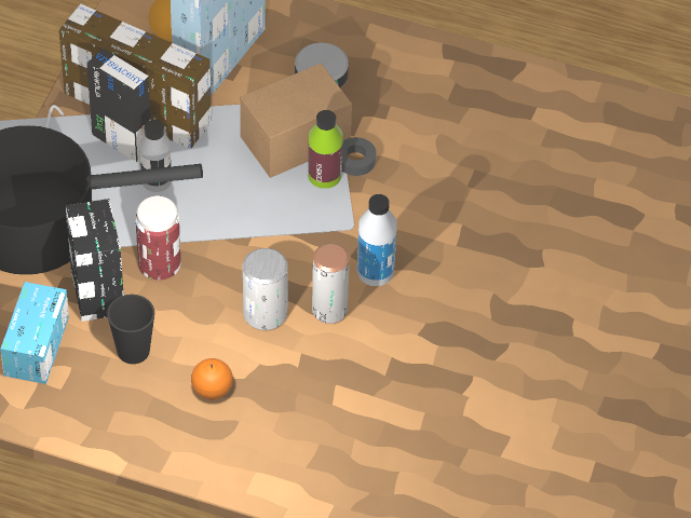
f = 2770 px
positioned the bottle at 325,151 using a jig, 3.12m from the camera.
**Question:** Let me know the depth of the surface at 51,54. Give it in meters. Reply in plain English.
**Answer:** 4m.

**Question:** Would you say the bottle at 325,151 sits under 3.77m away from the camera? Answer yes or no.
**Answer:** Yes

